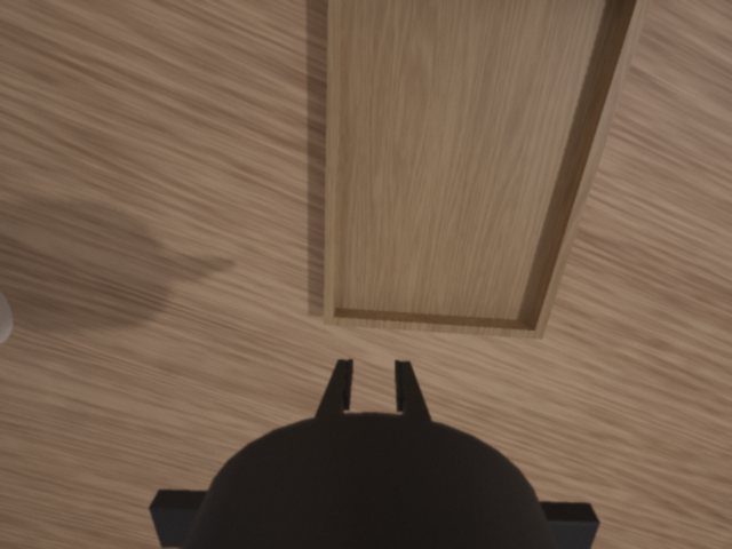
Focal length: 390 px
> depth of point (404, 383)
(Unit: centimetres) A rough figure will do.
14
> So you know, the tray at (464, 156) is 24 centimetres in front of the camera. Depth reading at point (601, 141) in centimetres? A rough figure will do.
22
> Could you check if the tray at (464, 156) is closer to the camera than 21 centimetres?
no
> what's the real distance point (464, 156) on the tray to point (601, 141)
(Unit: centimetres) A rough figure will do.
8
